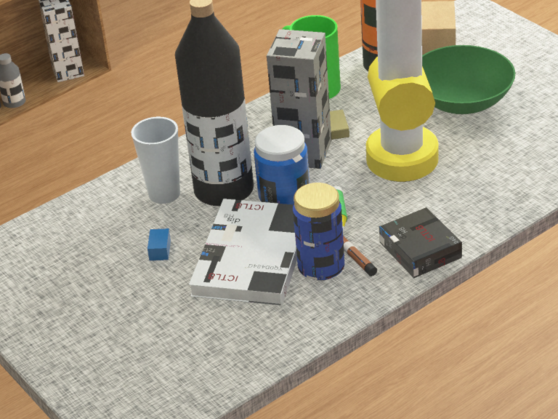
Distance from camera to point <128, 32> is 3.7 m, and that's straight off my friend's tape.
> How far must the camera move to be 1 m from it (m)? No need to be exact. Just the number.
2.7
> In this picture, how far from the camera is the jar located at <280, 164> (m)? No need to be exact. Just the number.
1.9
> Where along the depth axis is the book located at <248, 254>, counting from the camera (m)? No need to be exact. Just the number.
1.9
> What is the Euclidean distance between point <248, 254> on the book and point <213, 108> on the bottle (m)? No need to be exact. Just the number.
0.2
